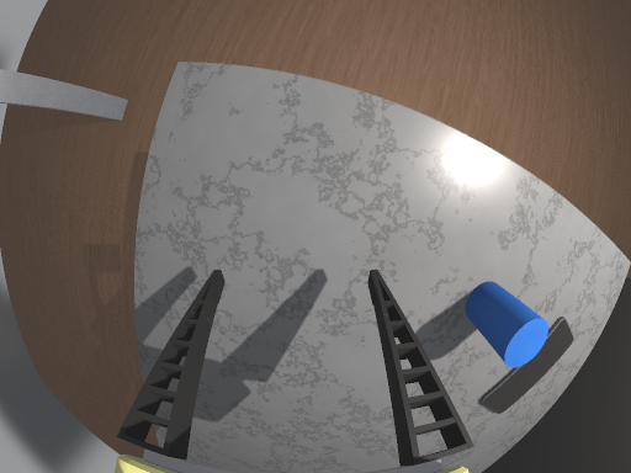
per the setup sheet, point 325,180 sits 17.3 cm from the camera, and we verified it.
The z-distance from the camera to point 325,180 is 17.3 cm.
